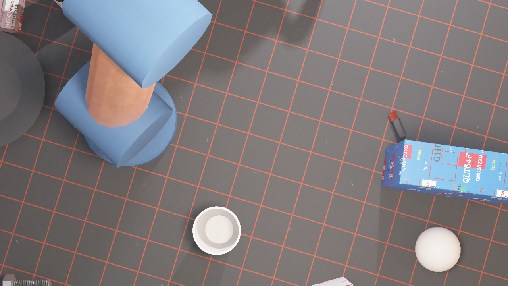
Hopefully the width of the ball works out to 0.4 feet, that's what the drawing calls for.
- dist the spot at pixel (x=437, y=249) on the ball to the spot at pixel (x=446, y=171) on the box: 0.6 feet
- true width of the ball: 0.2 feet
